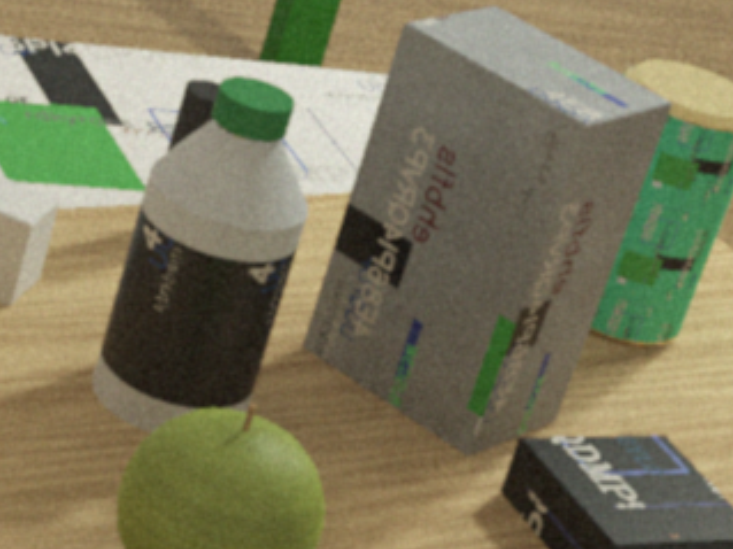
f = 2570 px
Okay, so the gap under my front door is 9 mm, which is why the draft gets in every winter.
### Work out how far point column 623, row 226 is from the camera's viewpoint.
1080 mm

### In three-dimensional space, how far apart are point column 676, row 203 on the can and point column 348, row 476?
235 mm

